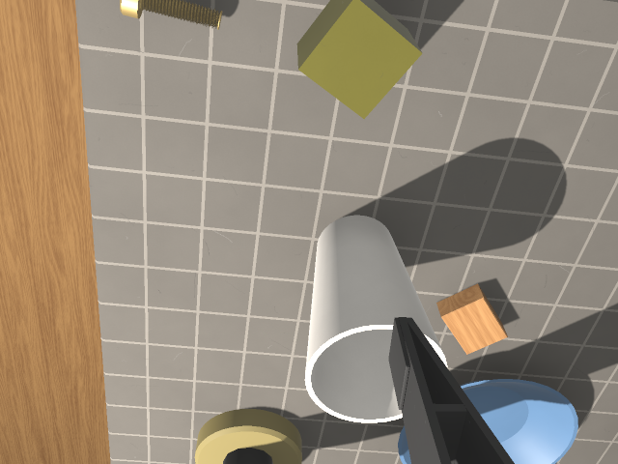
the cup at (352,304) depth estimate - 12 inches
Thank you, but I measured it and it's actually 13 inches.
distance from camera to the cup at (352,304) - 13 inches
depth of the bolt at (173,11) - 13 inches
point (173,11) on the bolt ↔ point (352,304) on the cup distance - 8 inches
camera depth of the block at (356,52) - 12 inches
